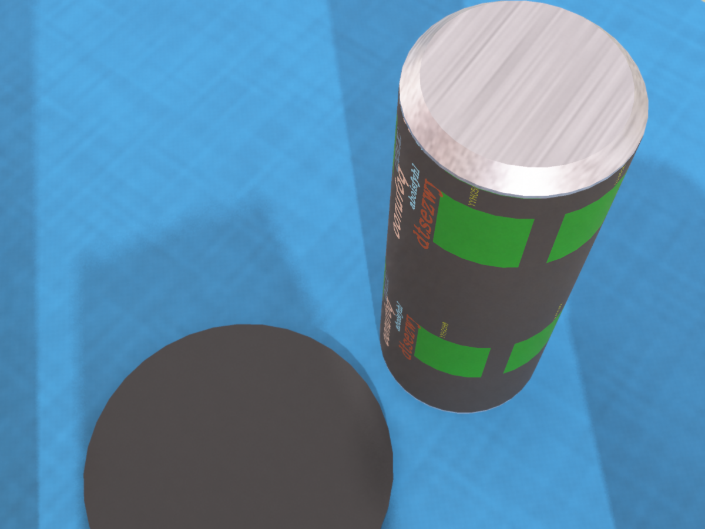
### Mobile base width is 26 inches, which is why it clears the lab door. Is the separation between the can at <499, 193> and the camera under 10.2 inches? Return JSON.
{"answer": true}

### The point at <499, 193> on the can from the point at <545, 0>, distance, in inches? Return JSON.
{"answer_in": 9}

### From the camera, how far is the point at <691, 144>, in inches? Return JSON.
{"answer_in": 13.9}

